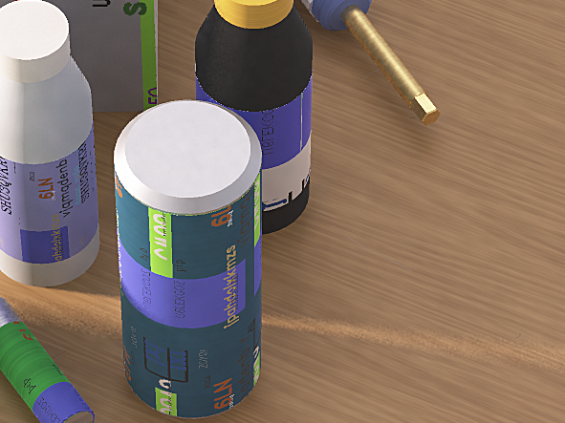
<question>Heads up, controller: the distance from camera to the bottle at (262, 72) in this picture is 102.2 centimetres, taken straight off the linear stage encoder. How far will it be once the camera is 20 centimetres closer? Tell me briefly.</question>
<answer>Going by the figure you gave, it's 82.2 centimetres.</answer>
